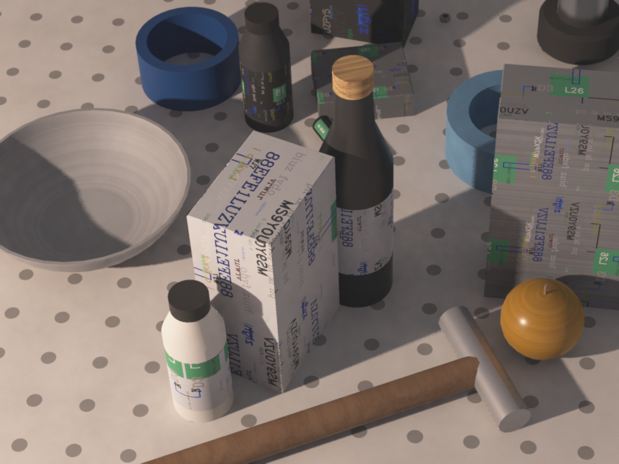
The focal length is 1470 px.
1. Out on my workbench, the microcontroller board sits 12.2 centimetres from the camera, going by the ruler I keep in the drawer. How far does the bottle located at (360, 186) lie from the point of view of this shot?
Roughly 110.8 centimetres.
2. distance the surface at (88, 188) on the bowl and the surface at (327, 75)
Roughly 24.6 centimetres.
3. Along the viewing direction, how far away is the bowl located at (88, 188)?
Roughly 131 centimetres.
